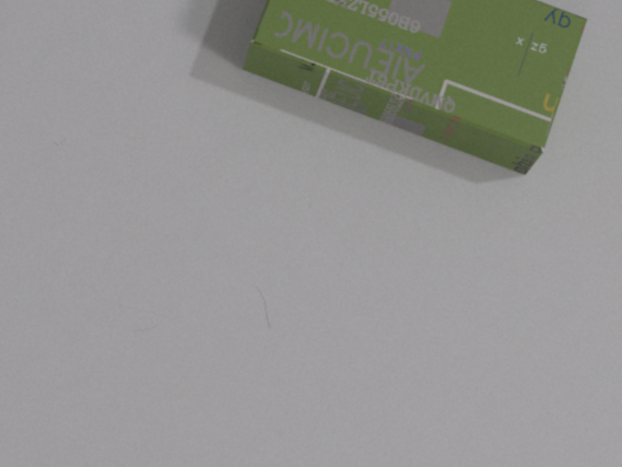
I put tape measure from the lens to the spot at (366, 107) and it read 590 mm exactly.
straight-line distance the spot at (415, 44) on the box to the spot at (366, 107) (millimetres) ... 23
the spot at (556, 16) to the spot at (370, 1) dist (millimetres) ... 49
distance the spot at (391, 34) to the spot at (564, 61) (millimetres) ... 45
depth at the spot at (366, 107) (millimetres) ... 590
